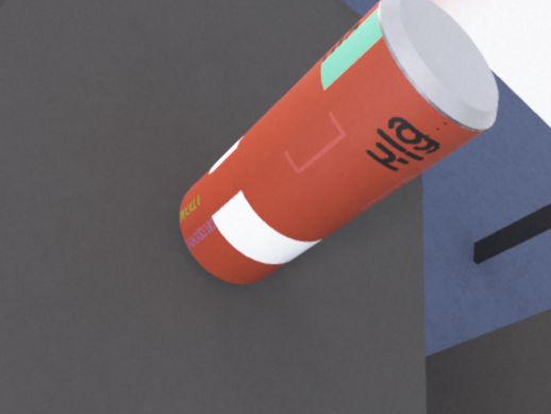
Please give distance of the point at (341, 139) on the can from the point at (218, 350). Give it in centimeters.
10.7 centimetres.
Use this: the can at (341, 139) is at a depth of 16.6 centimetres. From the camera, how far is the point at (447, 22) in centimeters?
17.2 centimetres.
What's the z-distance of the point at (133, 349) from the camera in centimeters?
19.7 centimetres.
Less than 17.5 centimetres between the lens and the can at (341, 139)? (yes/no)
Yes.
